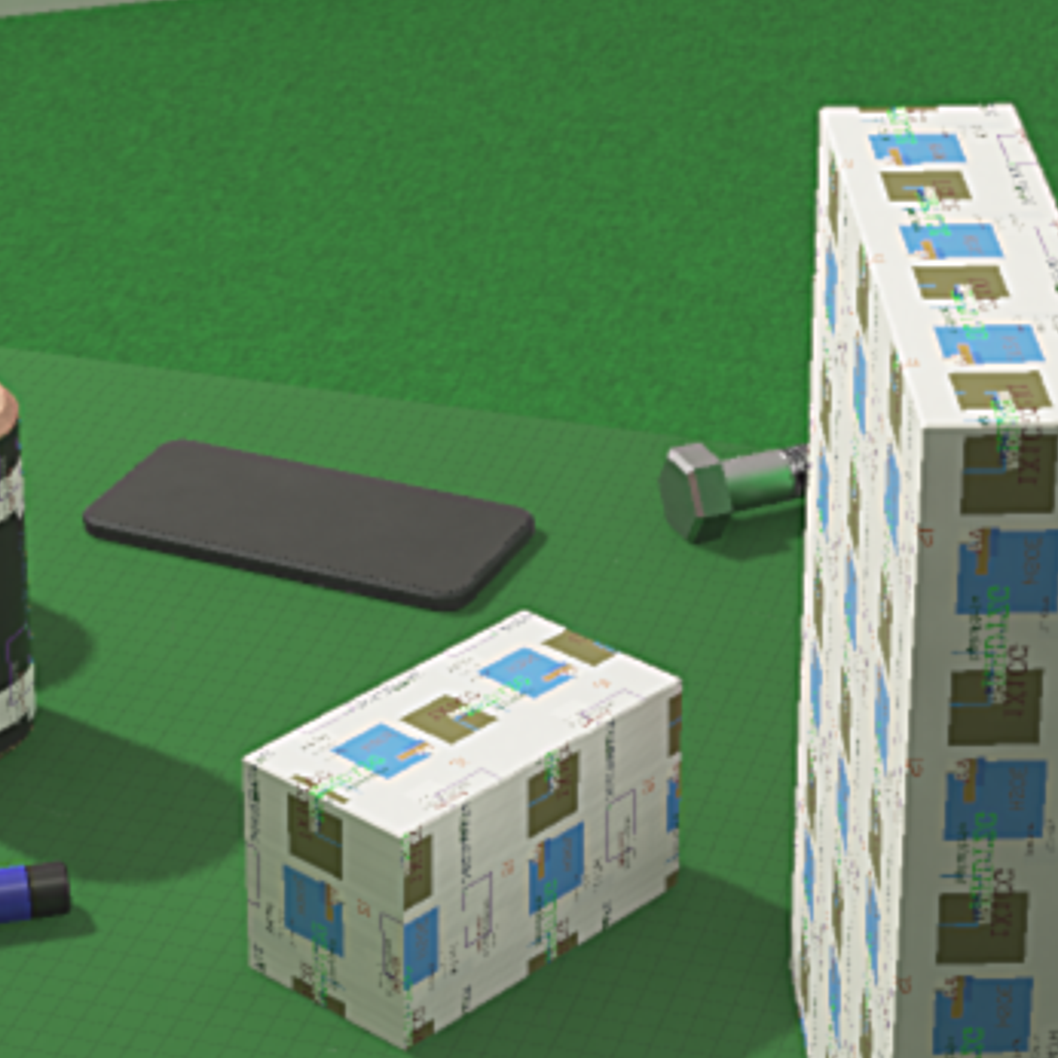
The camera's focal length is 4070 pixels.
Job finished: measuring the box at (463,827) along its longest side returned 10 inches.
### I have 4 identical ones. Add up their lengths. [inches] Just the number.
40

